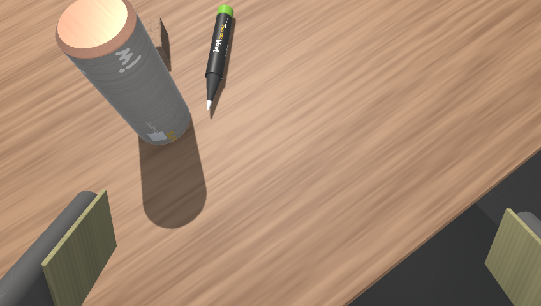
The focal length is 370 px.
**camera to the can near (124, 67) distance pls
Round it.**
About 24 cm.

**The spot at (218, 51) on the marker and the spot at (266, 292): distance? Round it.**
About 23 cm.

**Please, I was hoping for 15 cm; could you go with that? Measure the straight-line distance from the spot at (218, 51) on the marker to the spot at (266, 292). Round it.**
About 23 cm.

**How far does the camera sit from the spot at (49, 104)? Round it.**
About 37 cm.

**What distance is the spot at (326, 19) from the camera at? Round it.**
About 39 cm.

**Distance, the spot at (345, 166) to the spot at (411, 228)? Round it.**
About 7 cm.

